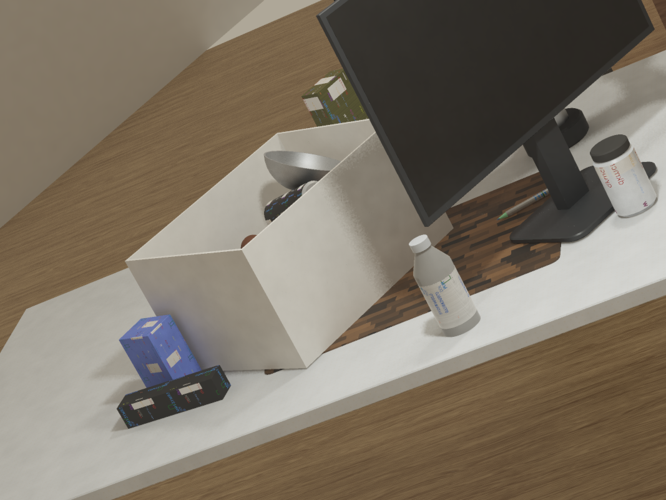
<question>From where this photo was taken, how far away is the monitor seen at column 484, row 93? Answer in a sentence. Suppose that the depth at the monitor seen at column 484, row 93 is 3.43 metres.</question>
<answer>It's 3.43 metres away.</answer>
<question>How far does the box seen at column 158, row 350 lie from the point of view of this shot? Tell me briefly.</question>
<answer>3.63 metres.</answer>
